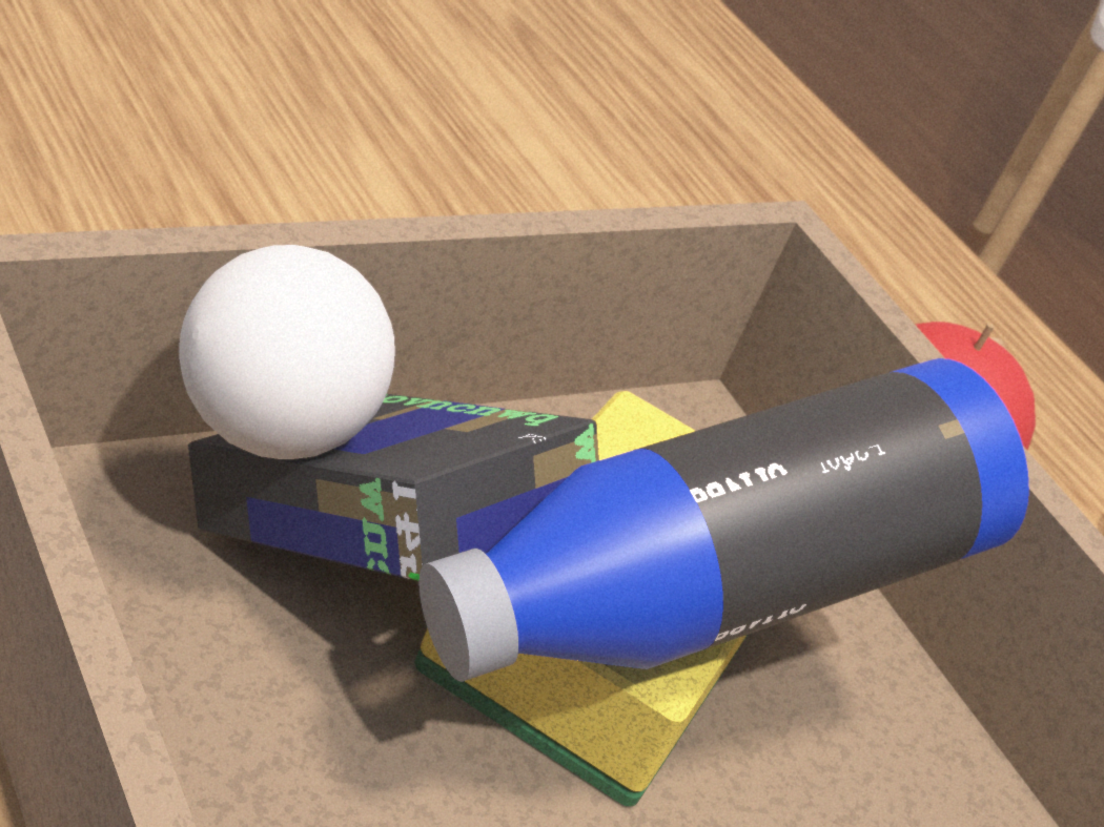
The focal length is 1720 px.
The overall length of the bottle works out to 16 centimeters.
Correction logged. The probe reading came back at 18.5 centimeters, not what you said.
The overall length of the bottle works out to 18.5 centimeters.
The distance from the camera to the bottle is 48.1 centimeters.
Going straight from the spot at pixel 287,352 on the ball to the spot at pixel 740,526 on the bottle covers 13.8 centimeters.
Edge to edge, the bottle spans 6 centimeters.
